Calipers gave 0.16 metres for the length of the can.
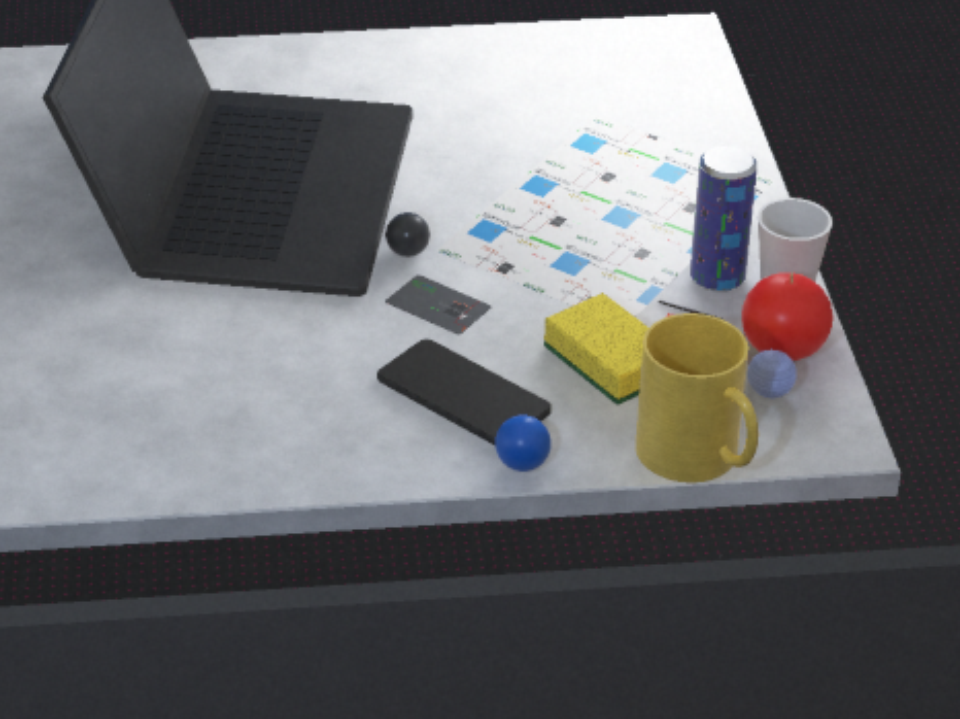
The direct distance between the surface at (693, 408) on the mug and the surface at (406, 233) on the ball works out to 0.46 metres.
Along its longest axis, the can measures 0.16 metres.
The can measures 0.06 metres across.
